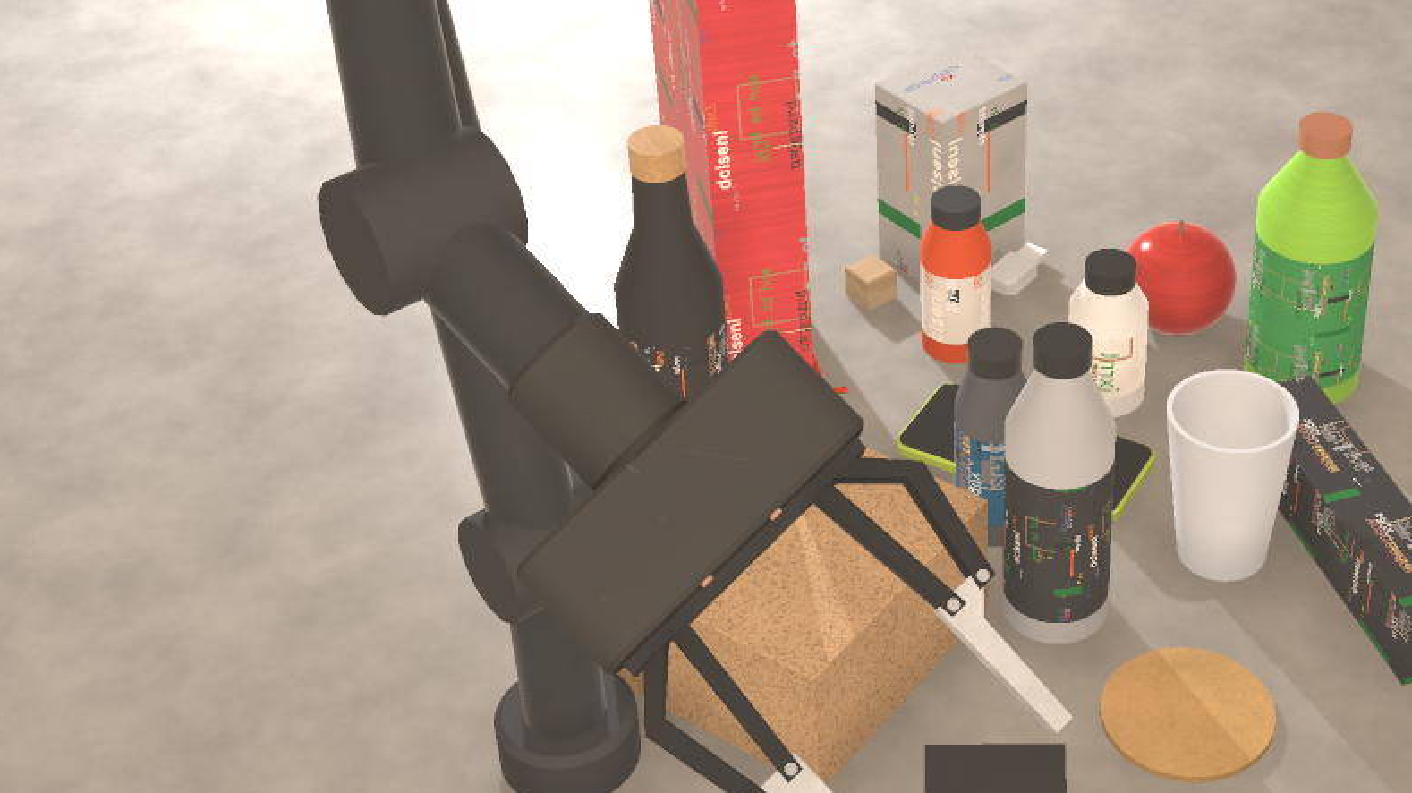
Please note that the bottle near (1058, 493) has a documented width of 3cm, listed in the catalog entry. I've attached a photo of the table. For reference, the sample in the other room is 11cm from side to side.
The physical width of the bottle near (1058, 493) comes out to 3cm.
